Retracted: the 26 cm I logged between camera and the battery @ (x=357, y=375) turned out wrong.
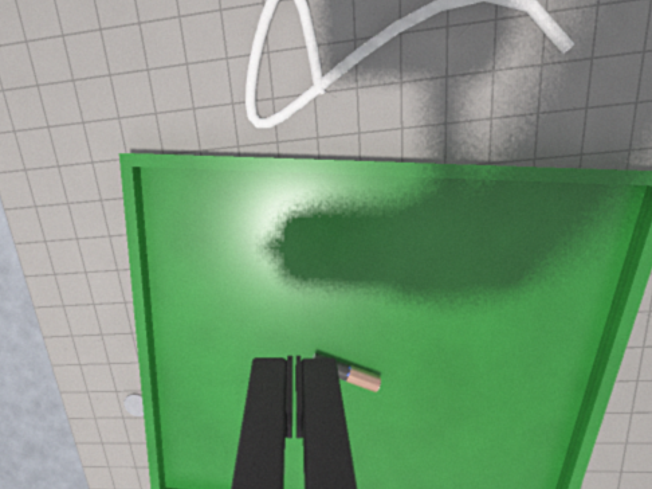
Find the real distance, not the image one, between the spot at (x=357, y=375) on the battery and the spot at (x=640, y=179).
About 17.7 cm.
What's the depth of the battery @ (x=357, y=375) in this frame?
About 22.5 cm.
